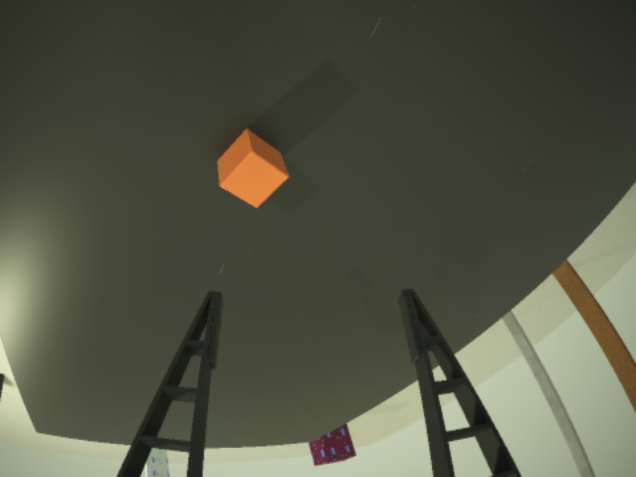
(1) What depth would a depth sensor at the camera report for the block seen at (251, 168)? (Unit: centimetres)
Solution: ~18.8 centimeters
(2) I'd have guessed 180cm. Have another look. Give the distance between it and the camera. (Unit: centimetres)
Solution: ~18.8 centimeters
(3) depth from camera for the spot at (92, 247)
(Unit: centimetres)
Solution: ~22.5 centimeters
